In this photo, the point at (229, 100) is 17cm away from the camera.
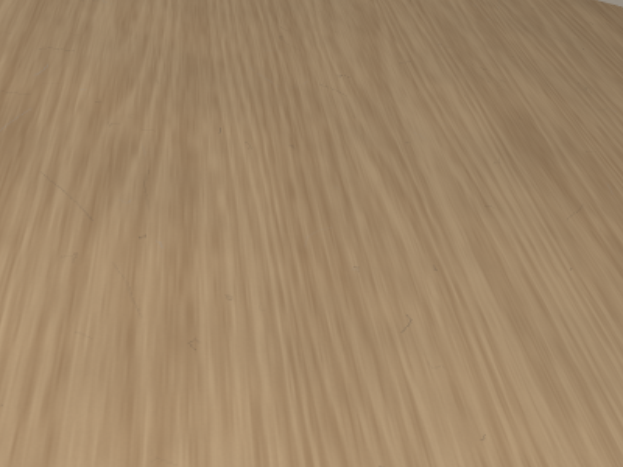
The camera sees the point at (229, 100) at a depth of 17cm.
